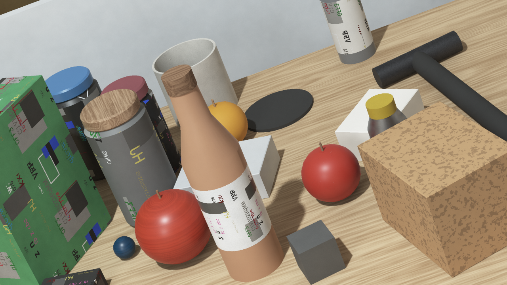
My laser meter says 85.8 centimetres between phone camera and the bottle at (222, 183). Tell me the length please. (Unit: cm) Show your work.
Depth ≈ 85.8 cm (your figure)
Edge pixels: (172, 67), (263, 277)
Span in the image = √((263 − 172)² + (277 − 67)²) = 229 px
Focal length ≈ 1210 px
Real span = depth × span in the image ÷ focal length = 85.8 × 229 ÷ 1210 = 16.2 cm
